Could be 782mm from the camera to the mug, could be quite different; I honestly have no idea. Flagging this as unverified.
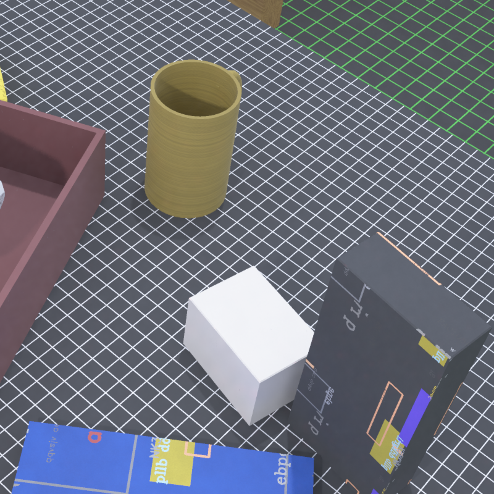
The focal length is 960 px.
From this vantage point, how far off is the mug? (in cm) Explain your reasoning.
True size ≈ 13.1 cm
Opposite edges: (176, 216), (200, 60)
Apparent size = sqrt((200 - 176)^2 + (216 - 60)^2) = 158 px
Depth = focal length * true size / apparent size = 960 * 13.1 / 158 = 79.6 cm
